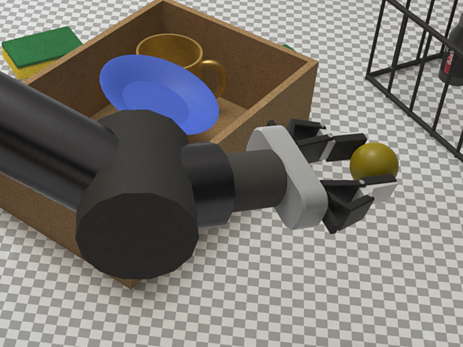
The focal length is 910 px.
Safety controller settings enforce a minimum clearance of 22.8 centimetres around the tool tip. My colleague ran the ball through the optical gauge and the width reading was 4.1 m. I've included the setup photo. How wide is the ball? 4.1 m can't be right. It looks like about 4.1 centimetres.
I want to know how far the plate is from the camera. 117.8 centimetres
